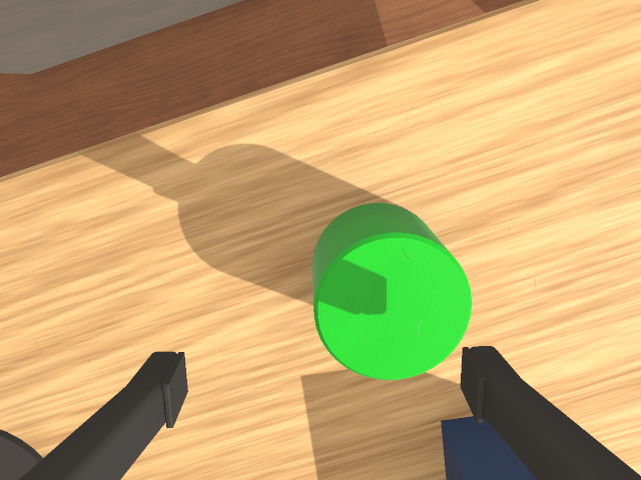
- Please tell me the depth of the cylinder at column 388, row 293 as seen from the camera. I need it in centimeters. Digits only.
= 20
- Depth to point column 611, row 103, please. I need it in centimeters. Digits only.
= 23.6
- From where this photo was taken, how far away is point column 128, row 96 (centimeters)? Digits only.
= 101.5
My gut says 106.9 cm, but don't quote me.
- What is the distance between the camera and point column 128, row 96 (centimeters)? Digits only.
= 101.5
